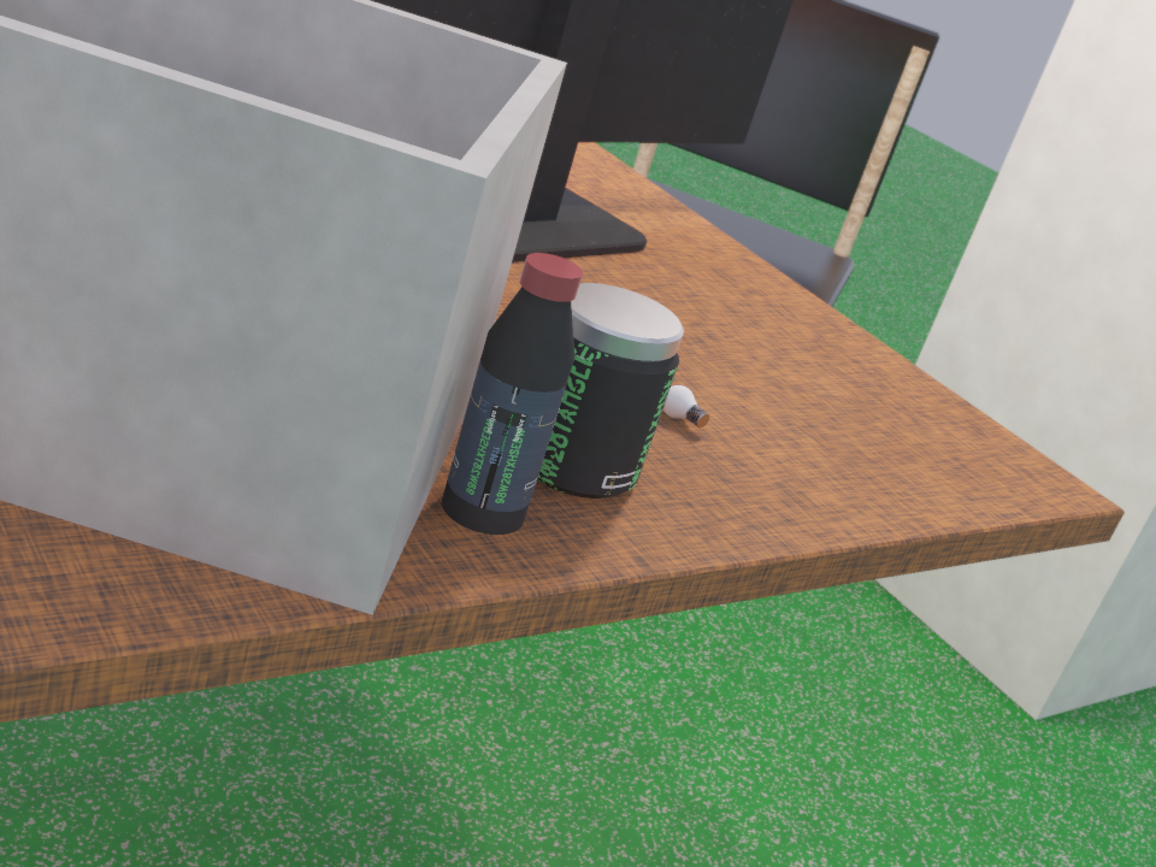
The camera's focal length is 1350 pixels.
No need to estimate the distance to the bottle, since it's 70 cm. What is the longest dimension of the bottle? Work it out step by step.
Distance ≈ 70.0 cm (as stated)
Opposite edges: (475, 529), (557, 256)
Apparent size = √((557 − 475)² + (529 − 256)²) = 285 px
Actual size = distance × apparent size / focal length = 70.0 × 285 / 1350 = 14.8 cm
